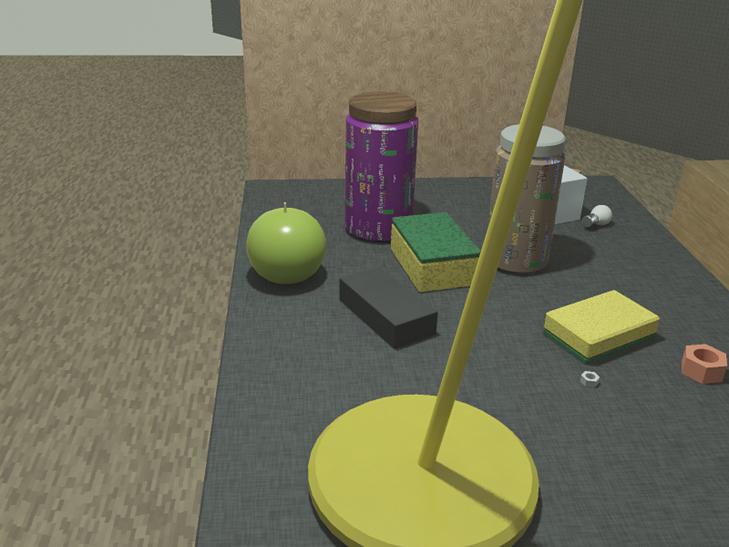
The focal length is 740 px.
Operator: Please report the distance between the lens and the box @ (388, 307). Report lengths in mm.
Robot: 669 mm
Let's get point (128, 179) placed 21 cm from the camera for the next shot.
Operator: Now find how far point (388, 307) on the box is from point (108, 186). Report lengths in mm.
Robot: 2609 mm
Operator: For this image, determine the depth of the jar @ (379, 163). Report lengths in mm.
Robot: 786 mm
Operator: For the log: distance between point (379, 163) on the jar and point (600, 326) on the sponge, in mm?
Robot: 286 mm
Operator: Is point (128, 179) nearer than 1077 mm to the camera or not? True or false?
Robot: false
